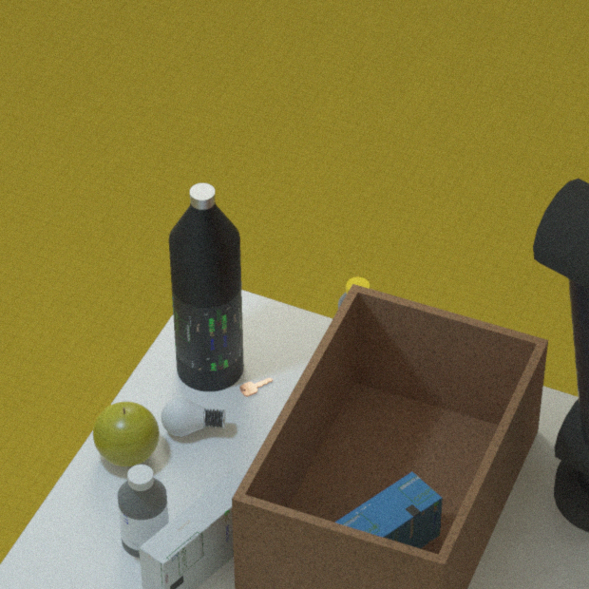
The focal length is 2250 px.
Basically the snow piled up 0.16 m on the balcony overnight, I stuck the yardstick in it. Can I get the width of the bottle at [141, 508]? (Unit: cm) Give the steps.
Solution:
Distance ~ 267.5 cm
Endpoints: (119, 512), (167, 508)
Size in the image = sqrt((167 - 119)**2 + (512 - 508)**2) = 48 px
True size = distance * size in the image / focal length = 267.5 * 48 / 2250 = 5.7 cm
